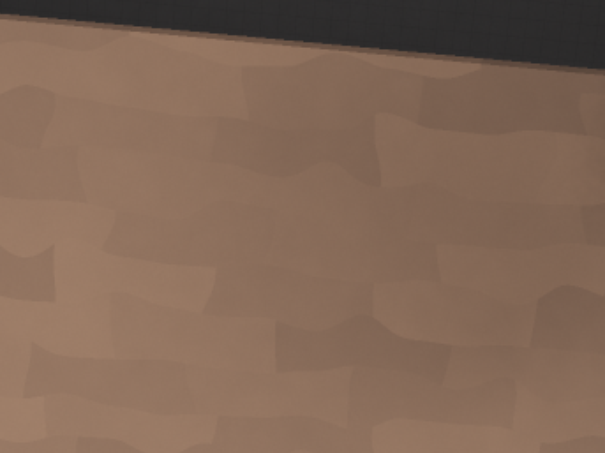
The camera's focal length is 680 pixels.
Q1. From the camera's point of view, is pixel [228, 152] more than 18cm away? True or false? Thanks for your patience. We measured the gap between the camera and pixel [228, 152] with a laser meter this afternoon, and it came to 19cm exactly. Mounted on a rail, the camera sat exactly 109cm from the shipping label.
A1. true

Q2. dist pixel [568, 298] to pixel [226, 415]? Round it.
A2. 10cm

